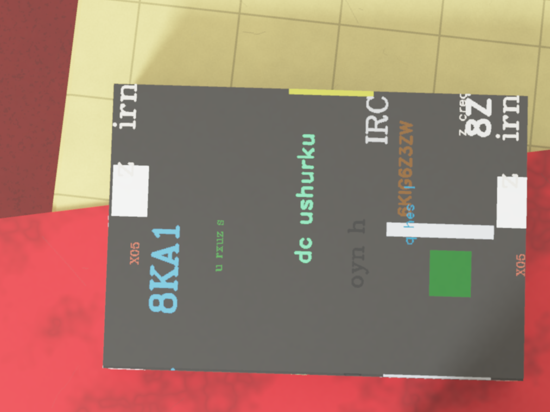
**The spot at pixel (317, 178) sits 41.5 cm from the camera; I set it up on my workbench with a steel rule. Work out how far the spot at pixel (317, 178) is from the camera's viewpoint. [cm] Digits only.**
41.5

